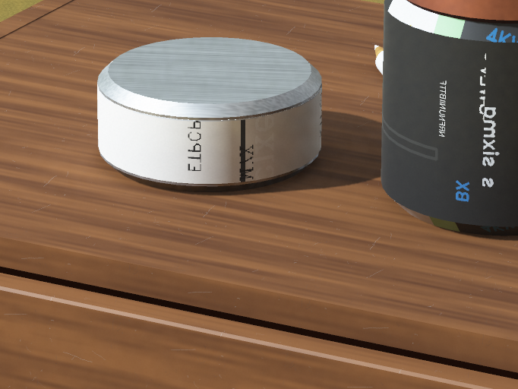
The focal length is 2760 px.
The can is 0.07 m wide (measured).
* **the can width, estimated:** 0.07 m
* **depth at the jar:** 0.82 m
